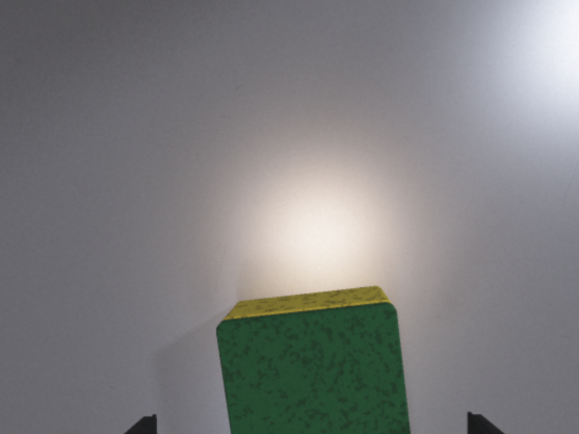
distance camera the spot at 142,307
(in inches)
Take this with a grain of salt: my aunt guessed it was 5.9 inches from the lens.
Maybe 7.5 inches.
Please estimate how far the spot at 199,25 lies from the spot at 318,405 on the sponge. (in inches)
Close to 6.9 inches.
